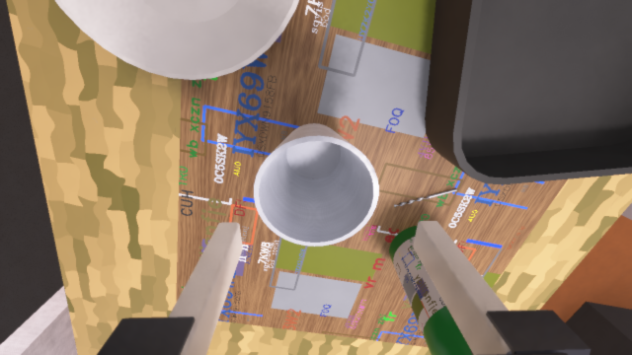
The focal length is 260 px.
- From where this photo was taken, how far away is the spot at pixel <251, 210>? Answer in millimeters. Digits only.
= 251
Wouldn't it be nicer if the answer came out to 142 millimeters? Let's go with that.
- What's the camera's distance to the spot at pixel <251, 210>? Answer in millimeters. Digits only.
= 251
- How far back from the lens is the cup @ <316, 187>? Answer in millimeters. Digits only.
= 223
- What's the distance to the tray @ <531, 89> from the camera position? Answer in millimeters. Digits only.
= 208
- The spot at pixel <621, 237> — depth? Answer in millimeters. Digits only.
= 1315
